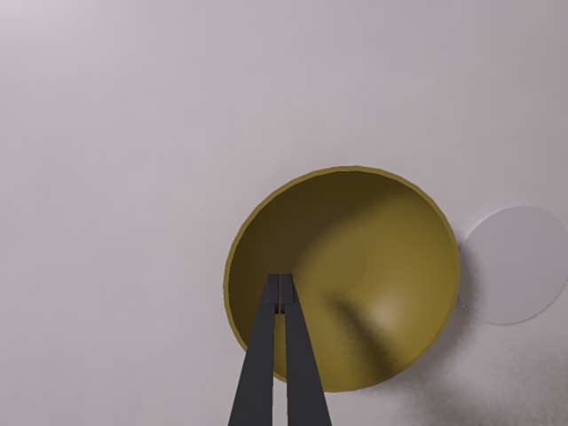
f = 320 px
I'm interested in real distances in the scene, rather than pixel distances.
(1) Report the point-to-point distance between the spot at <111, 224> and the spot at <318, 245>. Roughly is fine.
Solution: Roughly 0.15 m.
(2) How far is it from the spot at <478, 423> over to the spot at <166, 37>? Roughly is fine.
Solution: Roughly 0.41 m.
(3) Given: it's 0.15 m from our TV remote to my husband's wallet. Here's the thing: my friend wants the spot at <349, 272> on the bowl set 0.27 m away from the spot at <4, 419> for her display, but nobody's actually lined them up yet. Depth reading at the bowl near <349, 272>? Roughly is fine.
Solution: Roughly 0.24 m.
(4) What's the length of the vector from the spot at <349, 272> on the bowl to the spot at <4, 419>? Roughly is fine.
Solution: Roughly 0.29 m.
